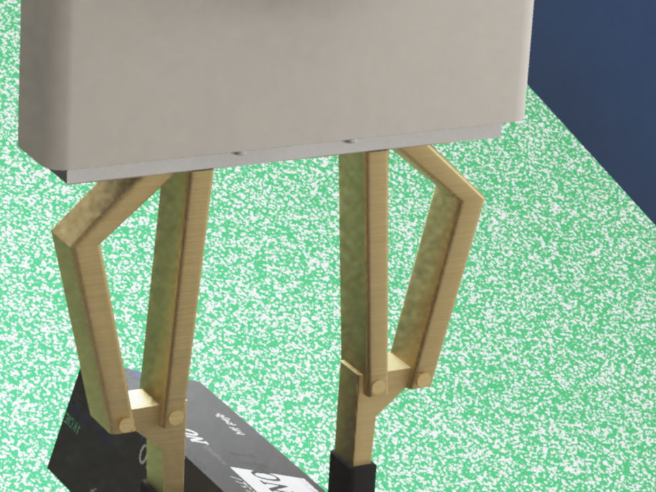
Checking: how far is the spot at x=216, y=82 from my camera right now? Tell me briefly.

It's roughly 81.3 centimeters from the lens.

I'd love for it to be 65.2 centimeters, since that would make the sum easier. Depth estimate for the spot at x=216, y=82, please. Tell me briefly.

About 81.3 centimeters from the camera.

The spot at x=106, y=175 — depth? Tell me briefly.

Roughly 81.2 centimeters.

